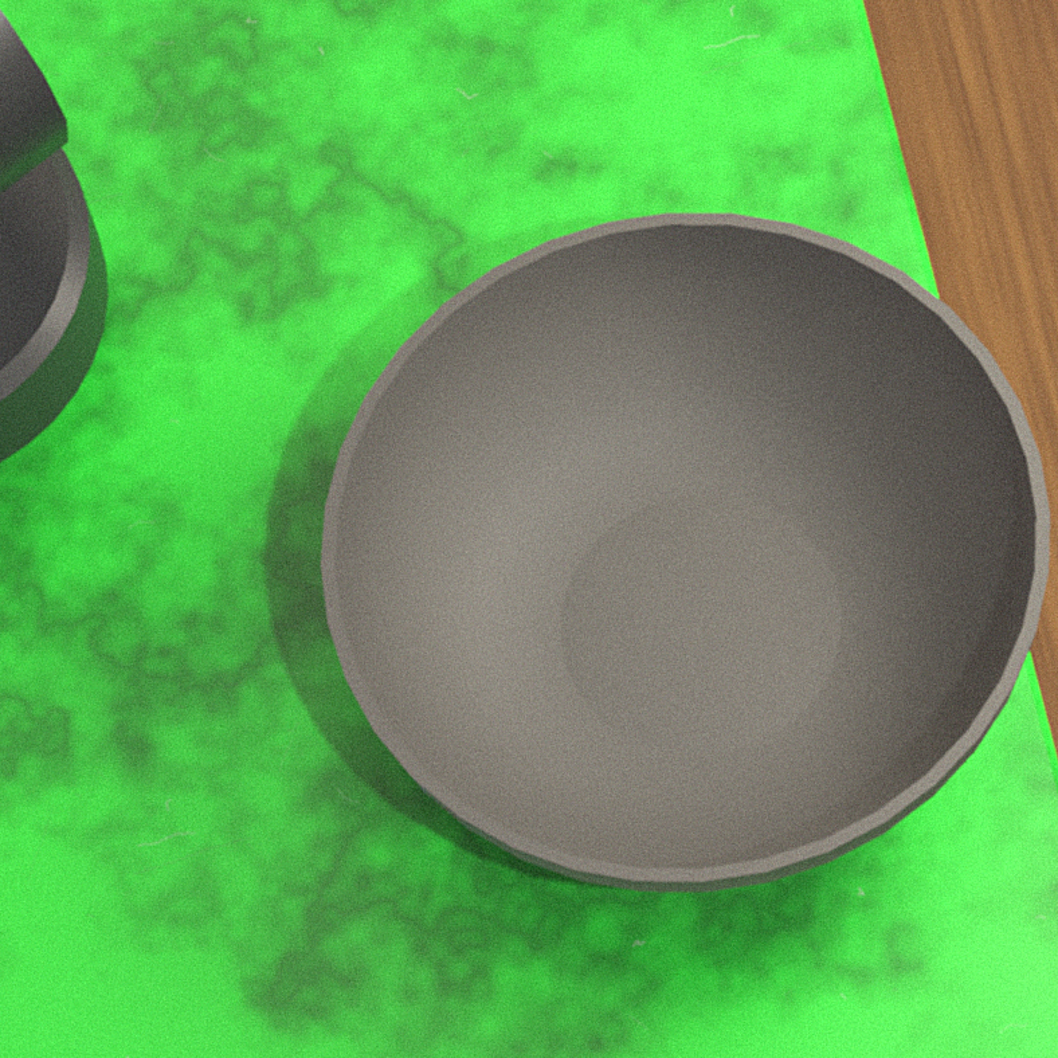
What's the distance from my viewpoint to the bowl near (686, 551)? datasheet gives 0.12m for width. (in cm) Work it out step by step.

Actual span = 12.0 cm (as stated)
Edge pixels: (323, 542), (1048, 562)
Apparent span = √((1048 - 323)² + (562 - 542)²) = 725 px
Focal length ≈ 6400 px
Depth = focal length × actual span / apparent span = 6400 × 12.0 / 725 = 105.9 cm
